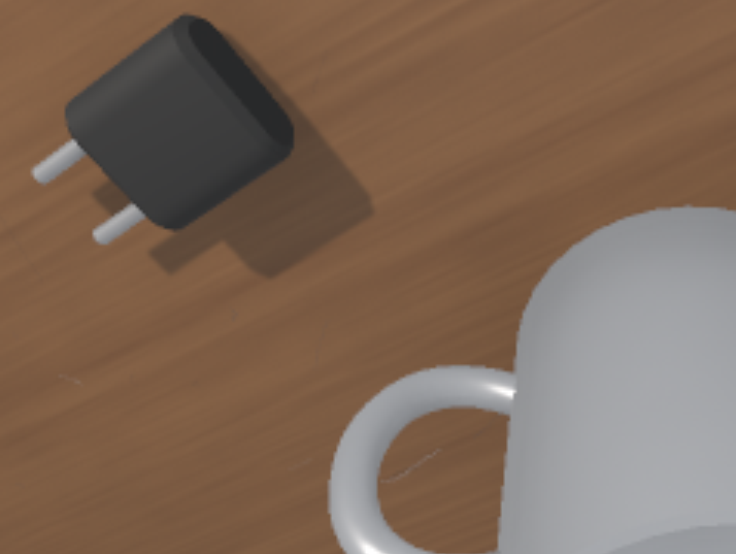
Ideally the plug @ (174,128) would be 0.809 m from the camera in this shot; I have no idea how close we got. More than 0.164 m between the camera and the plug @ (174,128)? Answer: Yep.
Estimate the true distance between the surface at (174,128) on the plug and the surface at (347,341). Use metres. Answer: 0.075
